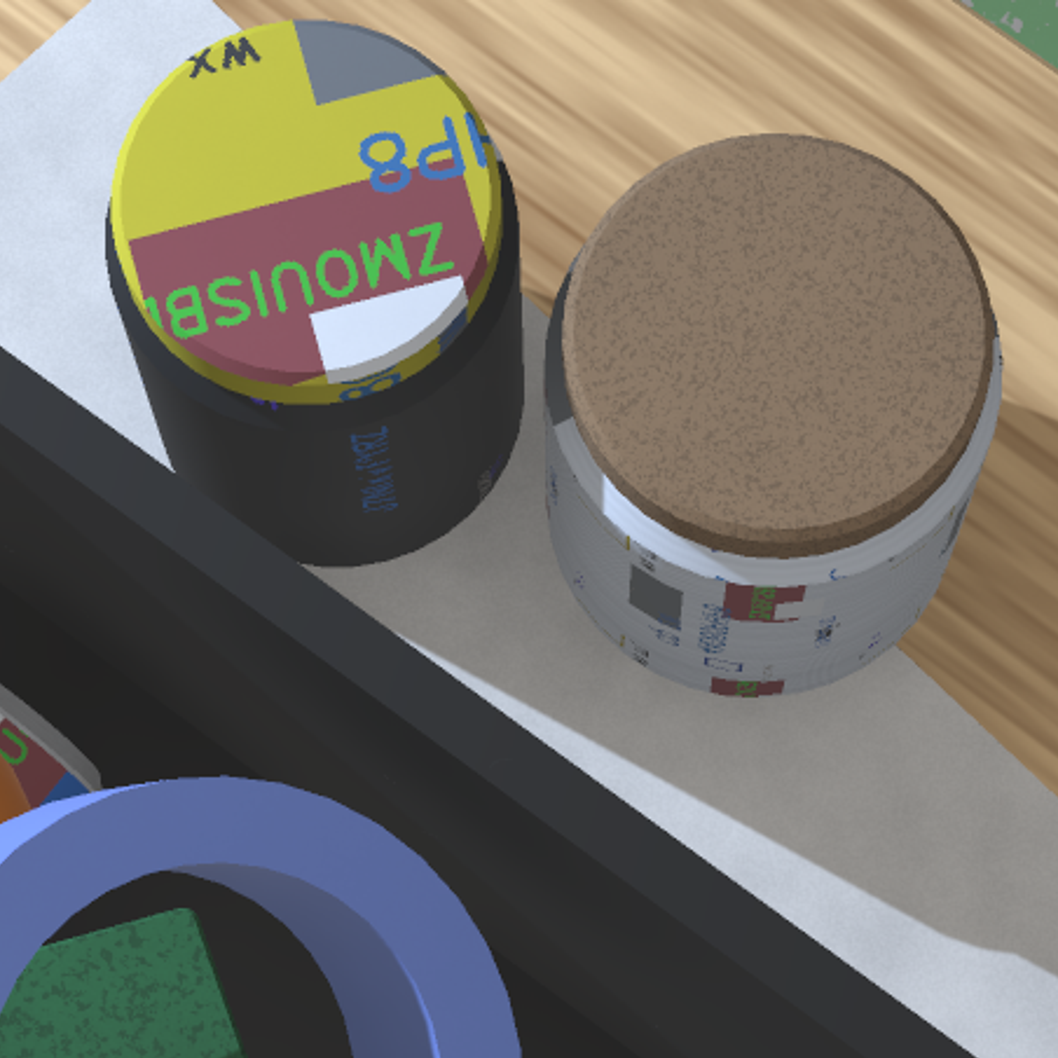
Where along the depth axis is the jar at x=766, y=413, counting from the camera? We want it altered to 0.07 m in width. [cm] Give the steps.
Real size ≈ 8.4 cm
Edge pixels: (546, 415), (995, 415)
Apparent size = 995 - 546 = 449 px
Focal length ≈ 3890 px
Distance = focal length · real size / apparent size = 3890 · 8.4 / 449 = 72.8 cm
